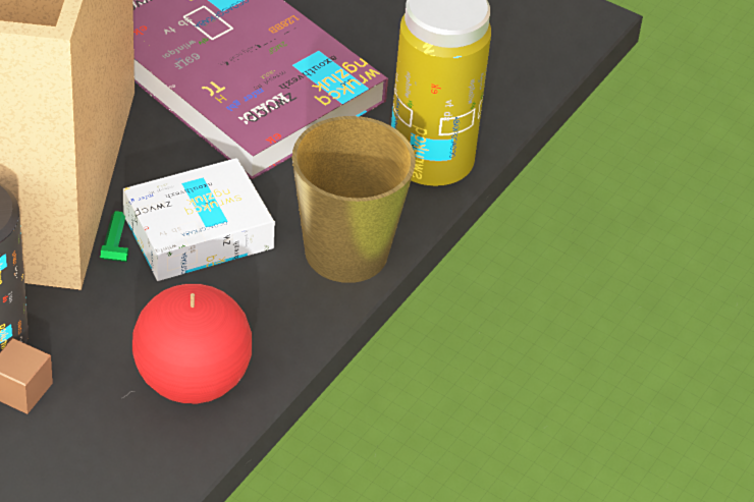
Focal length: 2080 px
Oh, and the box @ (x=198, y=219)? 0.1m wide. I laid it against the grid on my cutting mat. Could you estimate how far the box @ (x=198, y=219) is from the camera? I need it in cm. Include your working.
Physical span = 10.0 cm (from the question)
Edges: (134, 236), (261, 200)
Span in the image = sqrt((261 - 134)^2 + (236 - 200)^2) = 132 px
Depth = focal length * physical span / span in the image = 2080 * 10.0 / 132 = 157.6 cm
